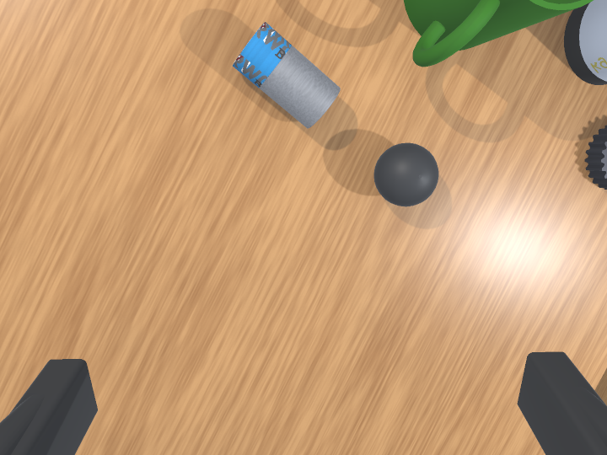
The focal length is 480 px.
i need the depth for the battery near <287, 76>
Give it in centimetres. 28.7 cm.
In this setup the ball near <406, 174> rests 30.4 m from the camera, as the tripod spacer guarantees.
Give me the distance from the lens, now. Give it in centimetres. Roughly 30.4 cm. The 30.4 m figure must have the wrong number or unit.
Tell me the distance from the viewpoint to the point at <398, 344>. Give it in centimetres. 36.8 cm.
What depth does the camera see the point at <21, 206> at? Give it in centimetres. 29.6 cm.
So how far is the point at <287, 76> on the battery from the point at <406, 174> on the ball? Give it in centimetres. 9.6 cm.
